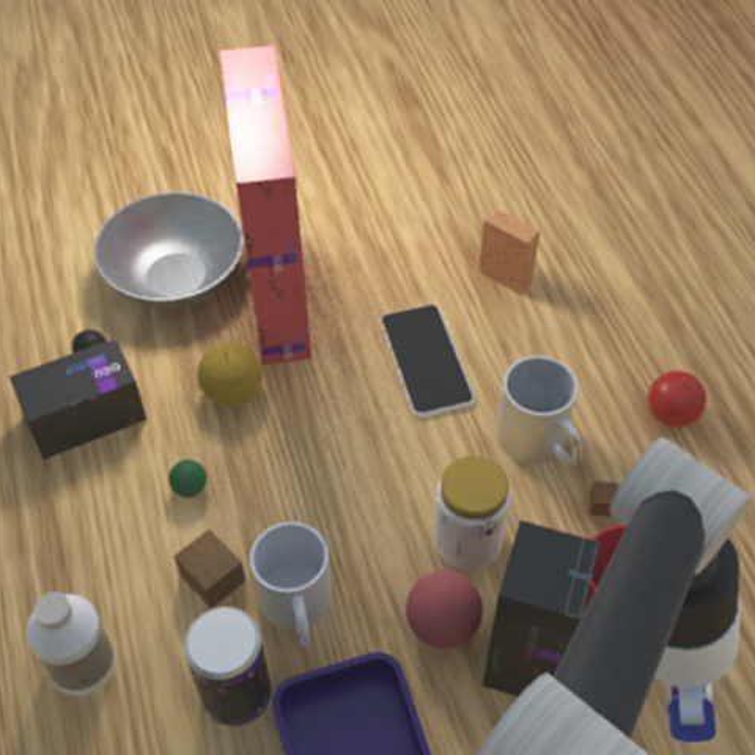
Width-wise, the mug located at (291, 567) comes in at 6.9 cm.
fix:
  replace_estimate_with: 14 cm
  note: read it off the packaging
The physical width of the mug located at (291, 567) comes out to 14 cm.
